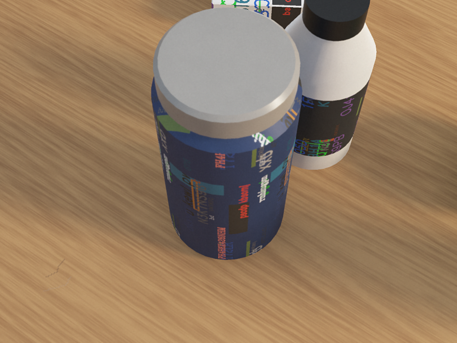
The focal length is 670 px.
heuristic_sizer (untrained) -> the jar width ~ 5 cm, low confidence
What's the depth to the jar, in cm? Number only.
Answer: 26
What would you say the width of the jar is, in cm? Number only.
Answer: 6
